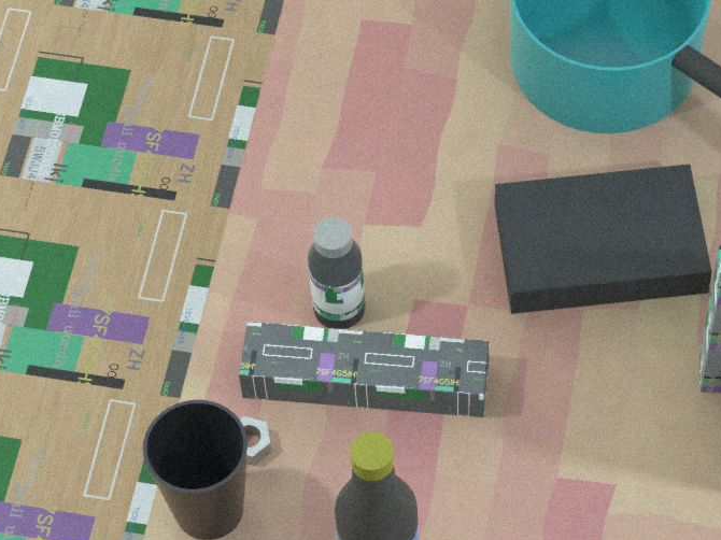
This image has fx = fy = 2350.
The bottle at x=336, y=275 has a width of 4 centimetres.
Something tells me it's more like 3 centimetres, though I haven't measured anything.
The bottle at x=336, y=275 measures 4 centimetres across.
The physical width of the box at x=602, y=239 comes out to 11 centimetres.
